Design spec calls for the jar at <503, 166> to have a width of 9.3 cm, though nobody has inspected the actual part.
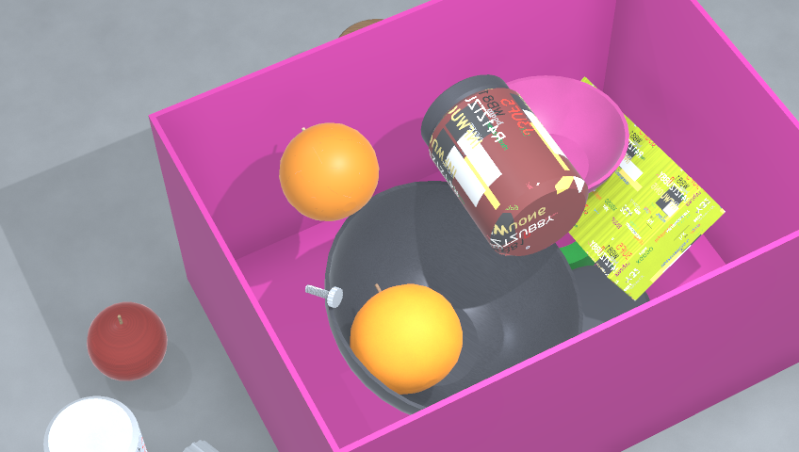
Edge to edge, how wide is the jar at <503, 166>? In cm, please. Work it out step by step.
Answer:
Distance ≈ 111.6 cm
Endpoints: (458, 197), (546, 131)
Apparent size = sqrt((546 - 458)^2 + (197 - 131)^2) = 110 px
Focal length ≈ 1580 px
True size = distance * apparent size / focal length = 111.6 * 110 / 1580 = 7.8 cm
